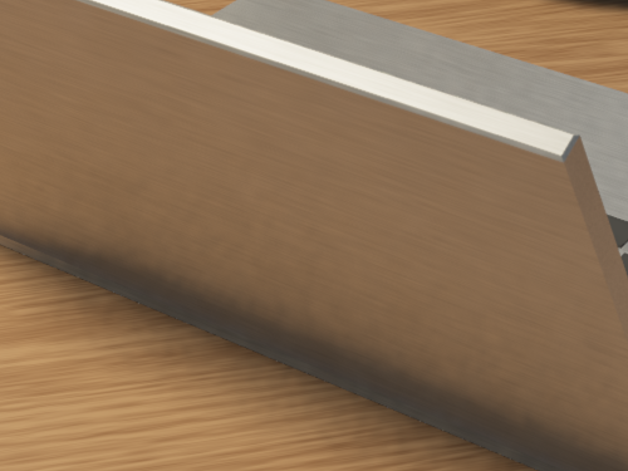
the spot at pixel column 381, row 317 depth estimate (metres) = 0.638
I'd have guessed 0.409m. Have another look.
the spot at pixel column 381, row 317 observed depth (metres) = 0.638
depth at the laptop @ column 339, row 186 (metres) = 0.57
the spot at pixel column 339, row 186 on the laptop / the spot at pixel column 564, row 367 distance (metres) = 0.083
